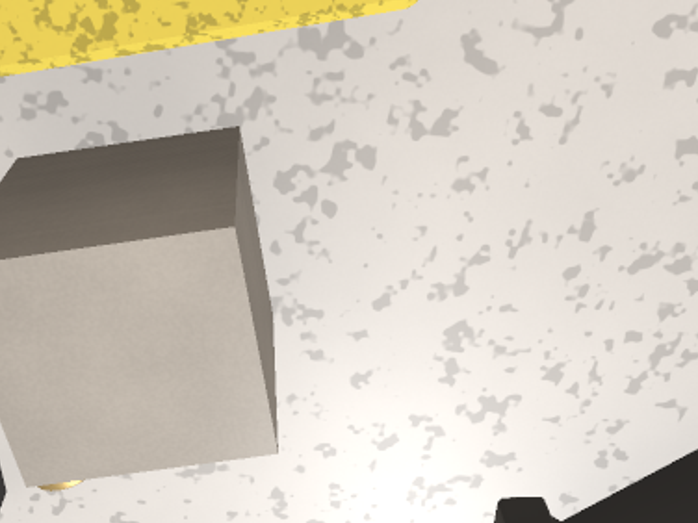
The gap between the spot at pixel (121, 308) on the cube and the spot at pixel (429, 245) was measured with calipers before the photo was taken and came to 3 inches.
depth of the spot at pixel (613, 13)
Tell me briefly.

Depth: 6 inches.

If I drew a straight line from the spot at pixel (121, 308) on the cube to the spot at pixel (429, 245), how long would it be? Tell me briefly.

Straight line: 3 inches.

